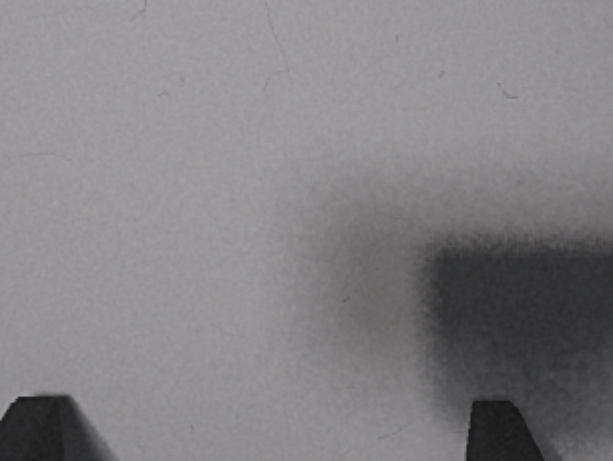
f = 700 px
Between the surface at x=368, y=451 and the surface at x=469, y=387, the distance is 0.026 metres.
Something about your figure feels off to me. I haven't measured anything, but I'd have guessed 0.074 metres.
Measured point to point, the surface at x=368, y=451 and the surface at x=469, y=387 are 0.026 metres apart.
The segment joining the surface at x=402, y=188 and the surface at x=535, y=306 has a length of 0.037 metres.
